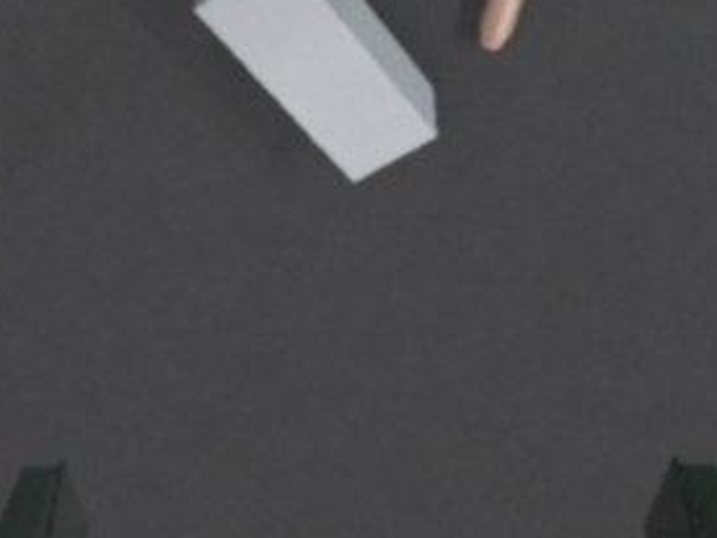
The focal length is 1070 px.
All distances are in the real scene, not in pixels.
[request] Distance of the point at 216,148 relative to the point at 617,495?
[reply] 32.7 centimetres
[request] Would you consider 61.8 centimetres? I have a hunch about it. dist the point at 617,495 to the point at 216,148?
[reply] 32.7 centimetres
